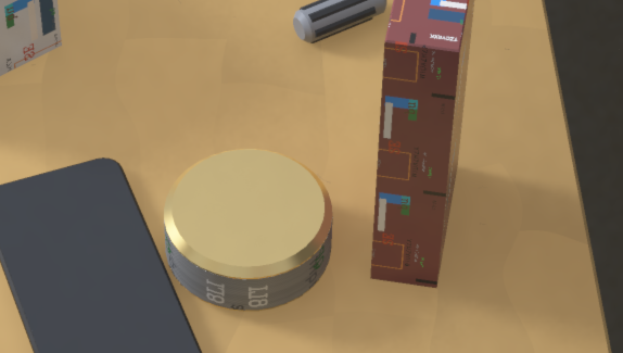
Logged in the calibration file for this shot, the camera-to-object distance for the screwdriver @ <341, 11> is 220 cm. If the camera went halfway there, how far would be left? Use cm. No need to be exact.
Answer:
110 cm.
